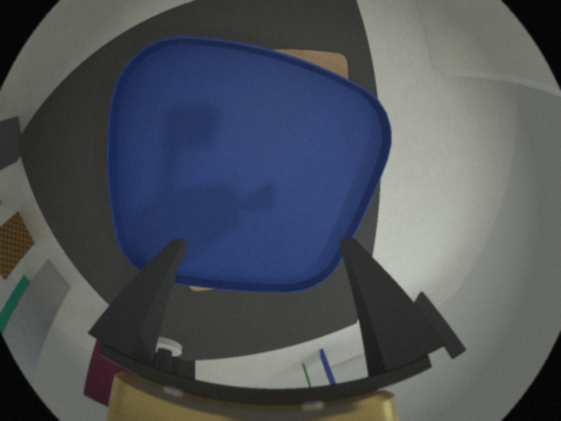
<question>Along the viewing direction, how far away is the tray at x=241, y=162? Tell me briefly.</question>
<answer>Roughly 18.9 cm.</answer>
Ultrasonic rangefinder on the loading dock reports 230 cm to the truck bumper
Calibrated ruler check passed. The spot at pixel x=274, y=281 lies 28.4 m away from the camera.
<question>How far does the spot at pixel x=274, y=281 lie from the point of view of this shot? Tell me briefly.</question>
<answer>I think there's been a mix-up: it looks like 28.4 cm, not 28.4 m.</answer>
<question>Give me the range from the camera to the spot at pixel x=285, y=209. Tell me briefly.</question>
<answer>I'd say 22.5 cm.</answer>
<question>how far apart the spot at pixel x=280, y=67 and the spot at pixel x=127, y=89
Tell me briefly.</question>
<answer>It's about 16.1 cm.</answer>
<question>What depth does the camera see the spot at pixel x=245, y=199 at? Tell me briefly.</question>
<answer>Estimated at 20.9 cm.</answer>
